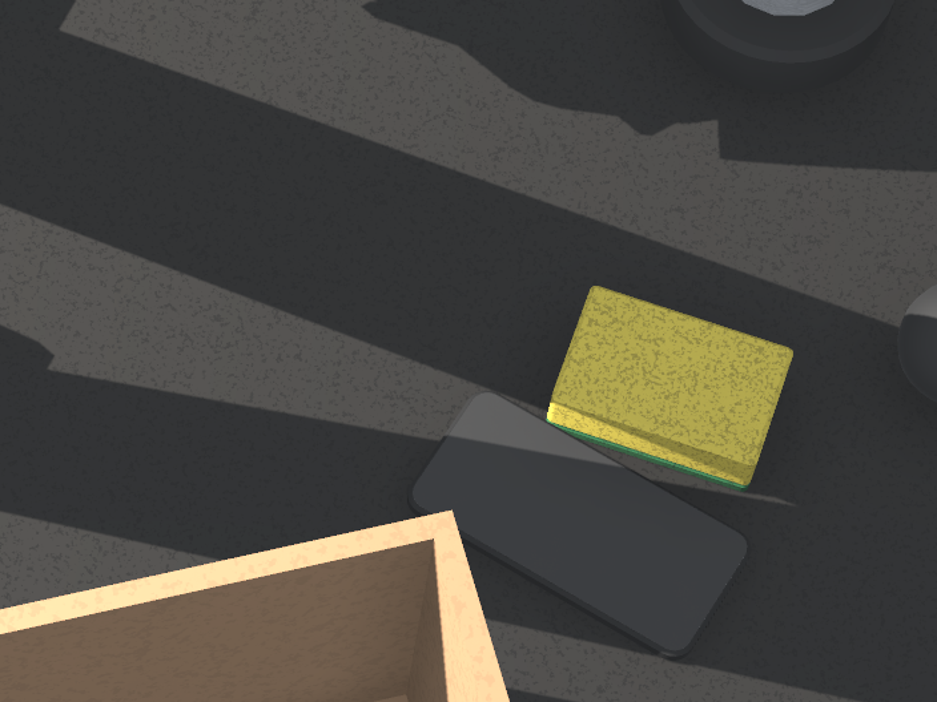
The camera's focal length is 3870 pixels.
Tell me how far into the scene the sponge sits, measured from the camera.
About 1.69 m.

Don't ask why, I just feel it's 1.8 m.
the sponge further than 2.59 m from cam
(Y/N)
N

